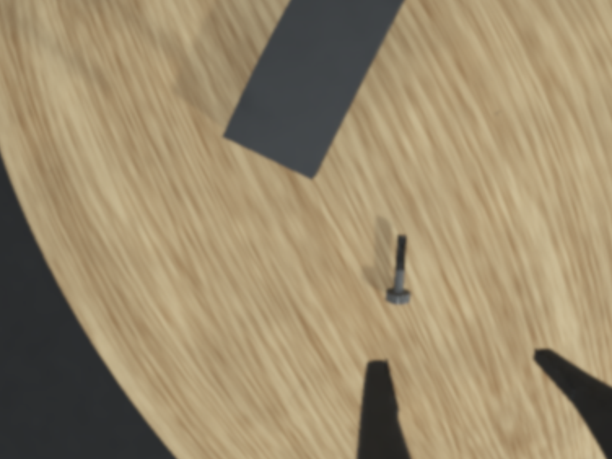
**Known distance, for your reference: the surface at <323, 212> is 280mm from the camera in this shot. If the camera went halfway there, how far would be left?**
140mm

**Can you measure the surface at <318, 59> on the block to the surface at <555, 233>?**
217mm

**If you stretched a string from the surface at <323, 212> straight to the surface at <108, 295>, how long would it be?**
200mm

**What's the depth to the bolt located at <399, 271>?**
270mm

